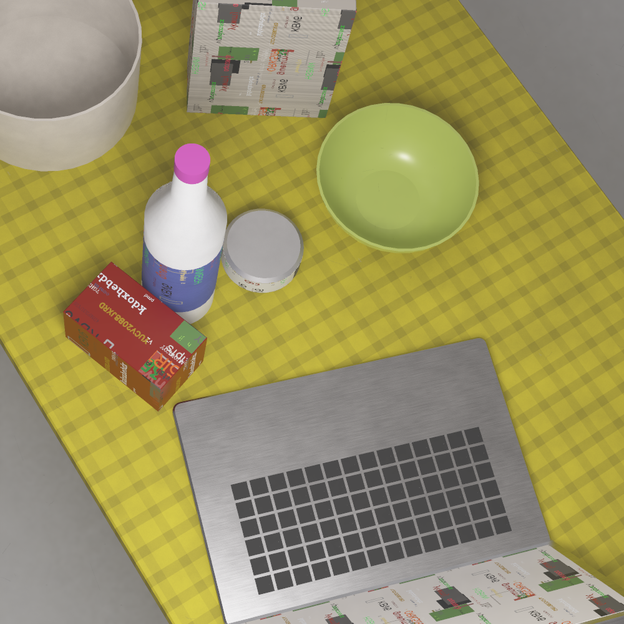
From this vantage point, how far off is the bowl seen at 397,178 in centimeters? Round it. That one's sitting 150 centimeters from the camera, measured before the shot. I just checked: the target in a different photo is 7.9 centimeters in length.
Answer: Relative to the camera, the bowl seen at 397,178 sits at a depth of 150 centimeters.
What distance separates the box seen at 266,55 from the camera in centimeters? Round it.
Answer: The z-distance from the camera to the box seen at 266,55 is 139 centimeters.
